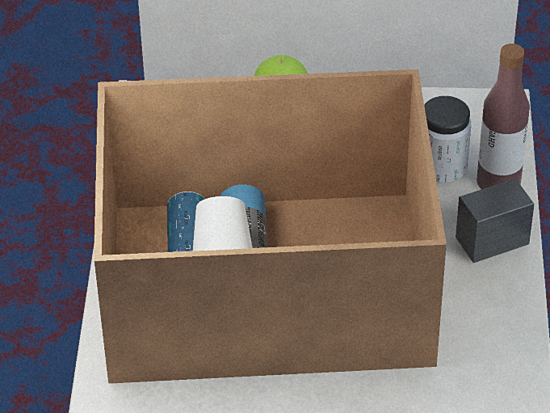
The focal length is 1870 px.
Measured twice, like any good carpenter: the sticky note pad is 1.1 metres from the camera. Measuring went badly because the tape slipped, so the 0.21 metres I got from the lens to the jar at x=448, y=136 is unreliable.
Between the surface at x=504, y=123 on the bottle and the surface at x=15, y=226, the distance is 1.54 metres.
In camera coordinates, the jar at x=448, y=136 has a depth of 2.44 metres.
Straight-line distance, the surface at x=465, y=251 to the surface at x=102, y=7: 1.91 metres.
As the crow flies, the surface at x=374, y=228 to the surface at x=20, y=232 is 1.39 metres.
